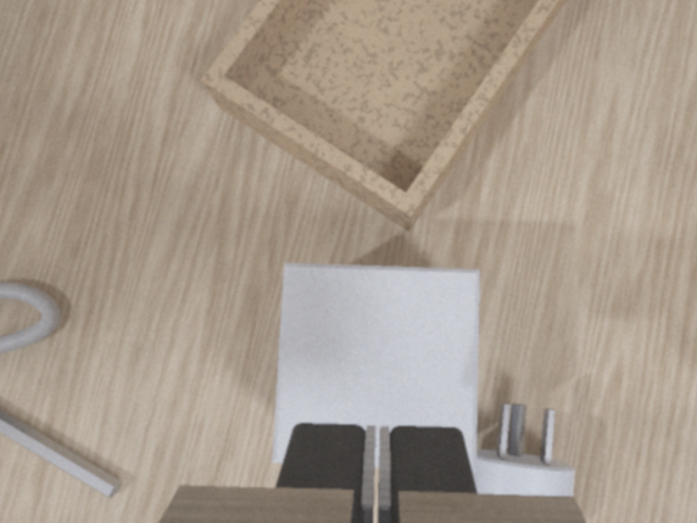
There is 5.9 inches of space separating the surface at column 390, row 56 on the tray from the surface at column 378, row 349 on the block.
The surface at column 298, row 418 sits 7.7 inches from the camera.
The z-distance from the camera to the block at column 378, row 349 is 7.7 inches.
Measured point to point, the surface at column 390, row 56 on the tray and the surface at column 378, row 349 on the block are 5.9 inches apart.
